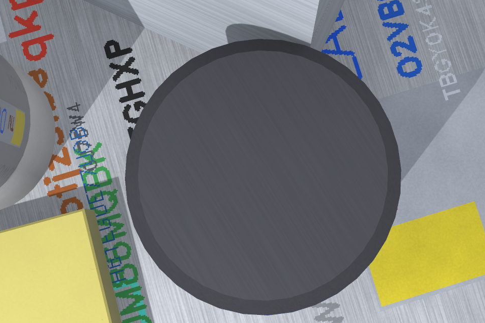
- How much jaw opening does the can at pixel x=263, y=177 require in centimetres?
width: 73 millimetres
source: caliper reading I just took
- 7.3 centimetres
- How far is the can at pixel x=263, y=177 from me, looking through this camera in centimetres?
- 26.7 centimetres
